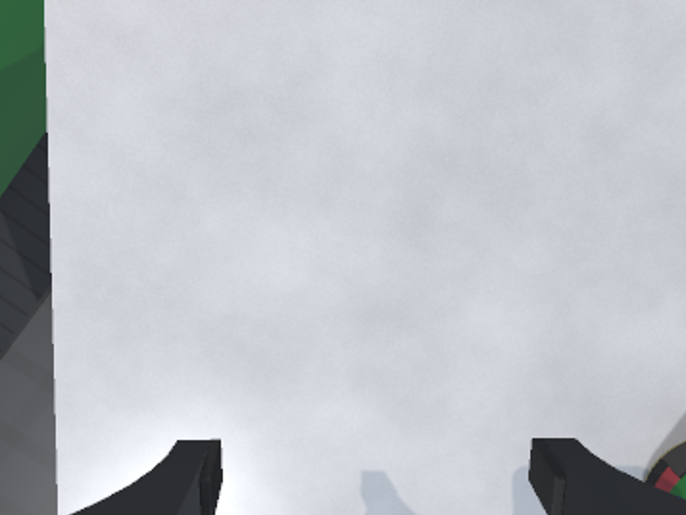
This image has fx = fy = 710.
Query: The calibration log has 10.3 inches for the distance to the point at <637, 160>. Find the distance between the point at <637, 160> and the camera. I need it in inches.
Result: 10.3 inches.
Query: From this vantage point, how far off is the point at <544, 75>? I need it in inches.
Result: ~9.9 inches.
